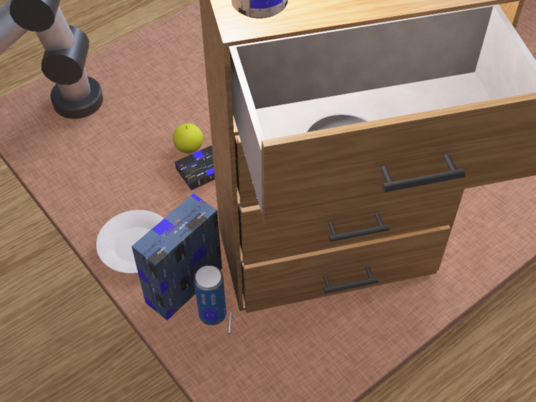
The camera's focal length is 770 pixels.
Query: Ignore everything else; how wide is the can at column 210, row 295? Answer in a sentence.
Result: In reality, the can at column 210, row 295 is 0.05m wide.
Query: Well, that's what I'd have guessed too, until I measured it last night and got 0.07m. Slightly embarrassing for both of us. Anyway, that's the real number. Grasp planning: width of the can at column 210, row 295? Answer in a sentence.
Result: Measured across, the can at column 210, row 295 comes to 0.07m.
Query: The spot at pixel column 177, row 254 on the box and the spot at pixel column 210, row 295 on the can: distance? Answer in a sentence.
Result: Between the spot at pixel column 177, row 254 on the box and the spot at pixel column 210, row 295 on the can, the distance is 0.13m.
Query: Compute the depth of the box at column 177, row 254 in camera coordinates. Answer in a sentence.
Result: The scene depth at the box at column 177, row 254 is 1.85m.
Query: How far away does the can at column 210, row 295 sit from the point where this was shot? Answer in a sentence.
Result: The scene depth at the can at column 210, row 295 is 1.86m.
